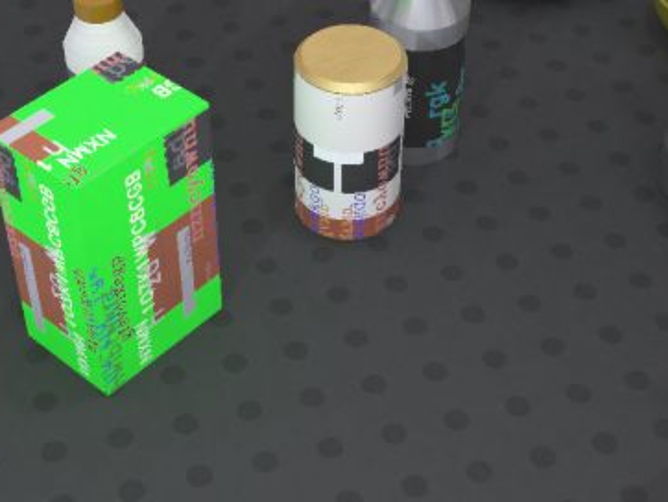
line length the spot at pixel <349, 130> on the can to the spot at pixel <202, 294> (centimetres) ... 12.7
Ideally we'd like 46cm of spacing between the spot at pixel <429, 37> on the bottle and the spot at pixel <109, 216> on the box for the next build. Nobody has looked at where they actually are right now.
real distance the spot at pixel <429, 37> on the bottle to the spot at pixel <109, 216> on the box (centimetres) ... 25.5
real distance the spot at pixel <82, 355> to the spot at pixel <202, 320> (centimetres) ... 7.8
